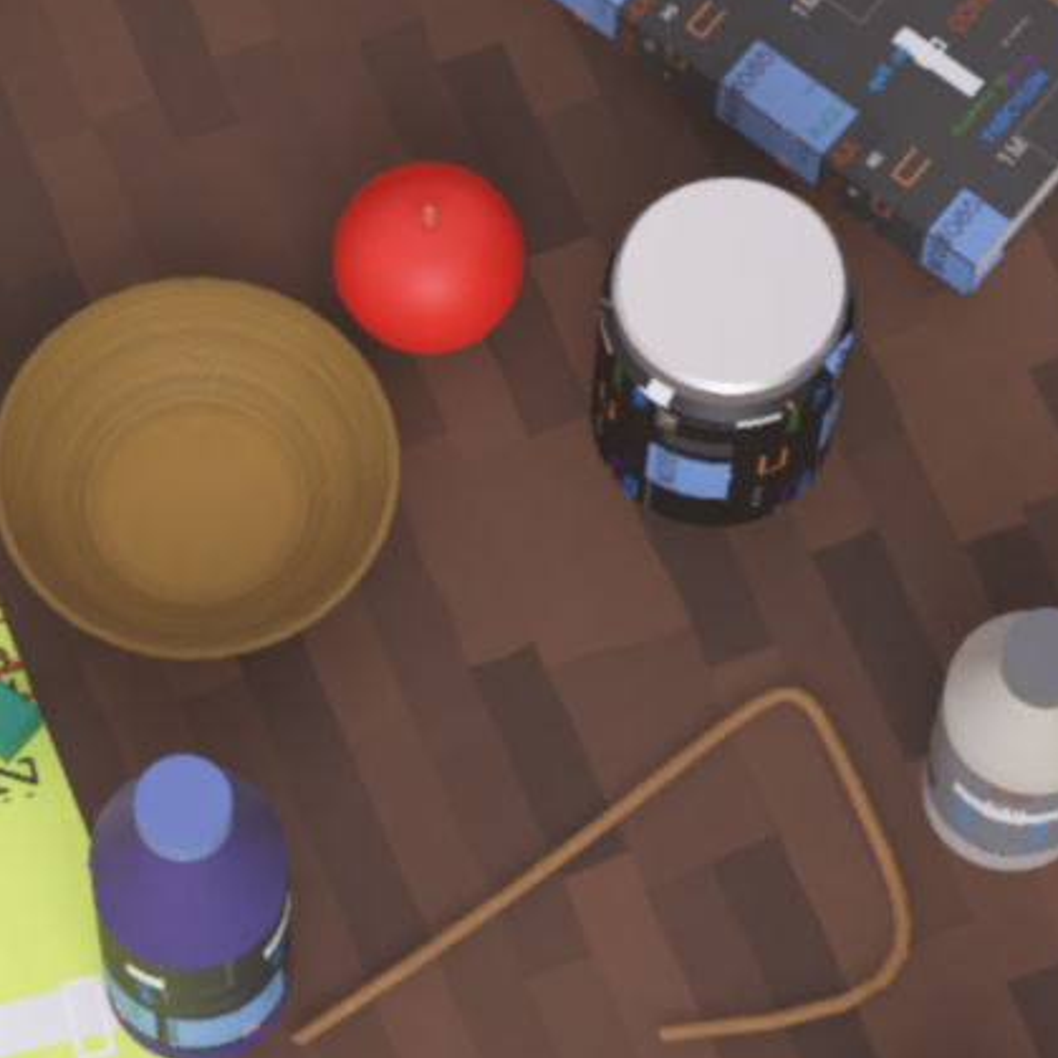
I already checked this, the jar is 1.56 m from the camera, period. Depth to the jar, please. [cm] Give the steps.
Distance ≈ 156.0 cm (from the question)
So the depth is 156.0 cm.
